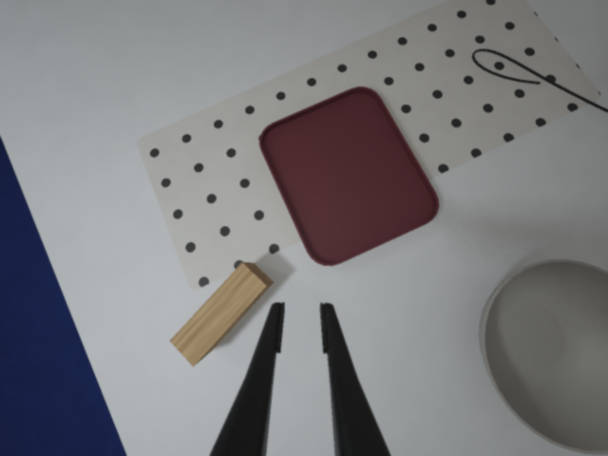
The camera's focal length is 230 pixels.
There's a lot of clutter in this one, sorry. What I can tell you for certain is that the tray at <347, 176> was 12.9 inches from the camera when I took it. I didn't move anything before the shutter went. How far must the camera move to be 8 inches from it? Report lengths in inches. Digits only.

4.9

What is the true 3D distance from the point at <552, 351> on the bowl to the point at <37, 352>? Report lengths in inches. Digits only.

60.9

